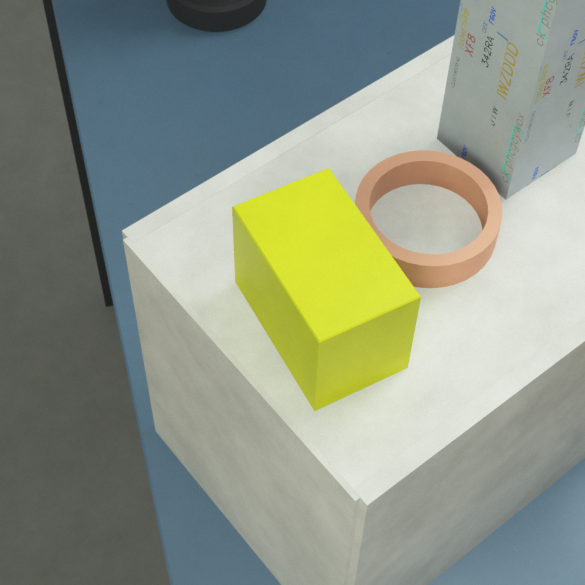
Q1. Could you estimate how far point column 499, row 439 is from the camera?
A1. 761 mm

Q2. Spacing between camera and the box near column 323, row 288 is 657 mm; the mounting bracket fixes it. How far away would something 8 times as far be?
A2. 5256 mm

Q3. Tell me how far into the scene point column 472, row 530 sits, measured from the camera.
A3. 893 mm

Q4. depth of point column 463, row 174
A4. 778 mm

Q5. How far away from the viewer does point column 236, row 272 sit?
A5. 739 mm

